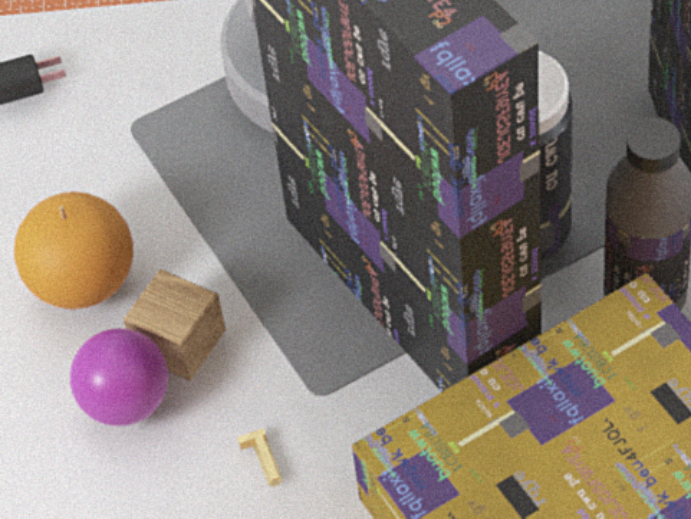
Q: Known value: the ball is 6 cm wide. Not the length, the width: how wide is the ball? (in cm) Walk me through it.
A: Actual size ~ 6.0 cm (given)
So the width is 6.0 cm.
